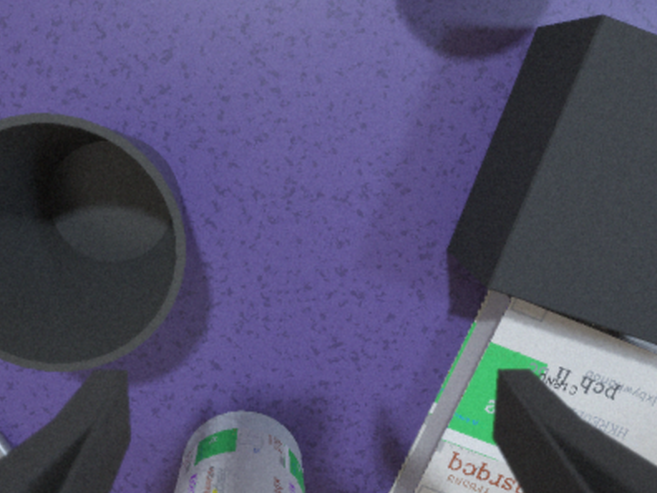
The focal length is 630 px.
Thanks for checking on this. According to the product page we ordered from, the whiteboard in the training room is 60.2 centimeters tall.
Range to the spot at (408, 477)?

~30.9 centimeters

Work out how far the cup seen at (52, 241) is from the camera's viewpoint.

~26.1 centimeters

